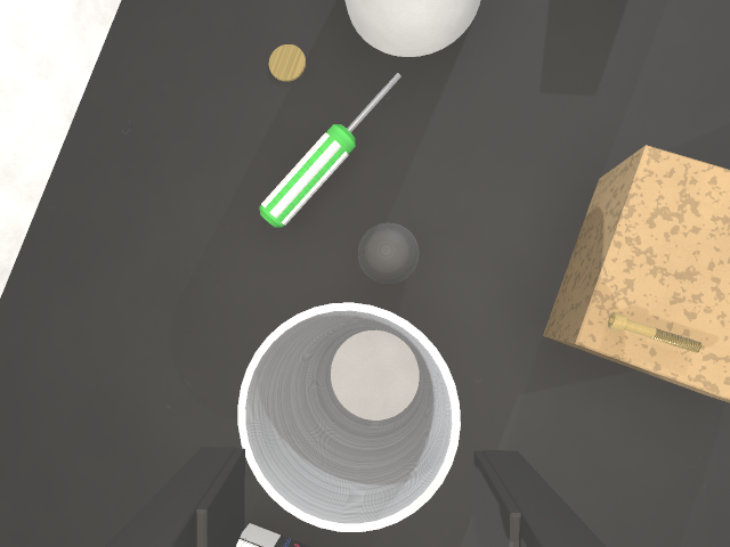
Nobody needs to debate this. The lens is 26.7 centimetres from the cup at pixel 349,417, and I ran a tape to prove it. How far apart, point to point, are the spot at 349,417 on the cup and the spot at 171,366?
12 centimetres

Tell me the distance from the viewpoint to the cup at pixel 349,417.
26.7 centimetres

